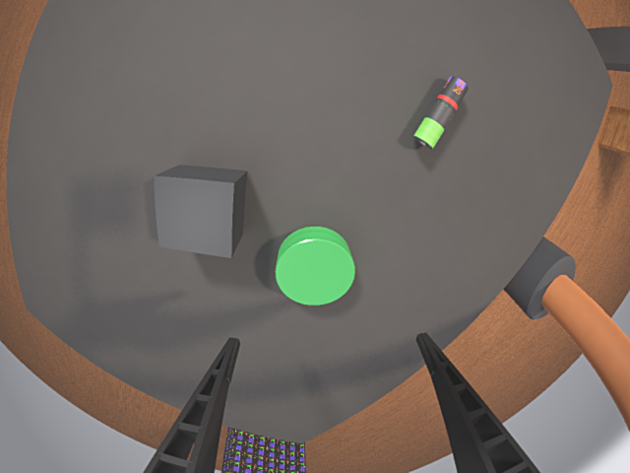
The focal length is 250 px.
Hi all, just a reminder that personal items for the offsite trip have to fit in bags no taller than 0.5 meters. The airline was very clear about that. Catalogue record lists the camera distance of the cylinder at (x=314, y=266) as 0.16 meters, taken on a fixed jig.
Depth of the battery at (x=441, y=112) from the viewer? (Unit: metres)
0.13 meters
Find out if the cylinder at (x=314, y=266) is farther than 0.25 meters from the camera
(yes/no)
no
